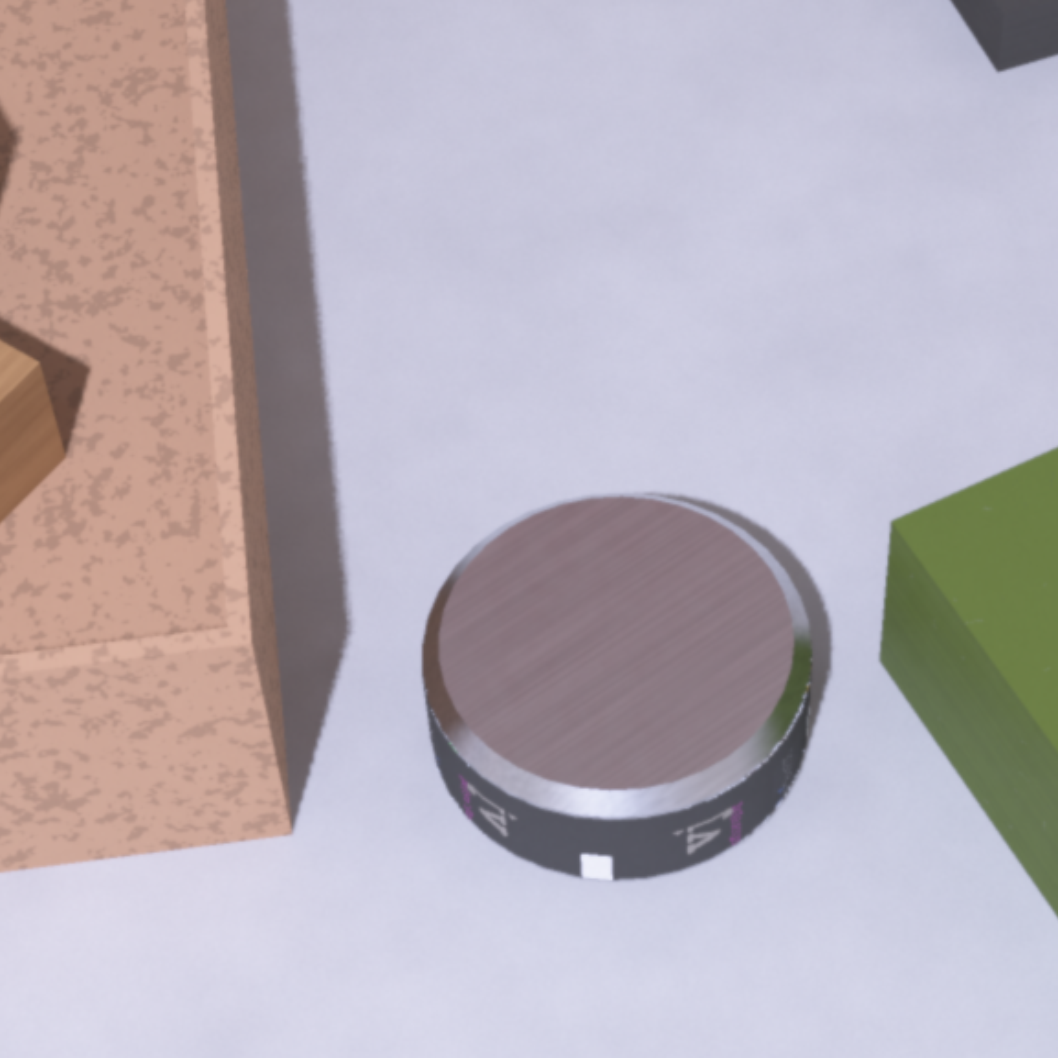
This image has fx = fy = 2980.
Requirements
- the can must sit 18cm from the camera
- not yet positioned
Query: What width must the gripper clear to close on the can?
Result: 8.3cm
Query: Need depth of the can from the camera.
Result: 63.7cm
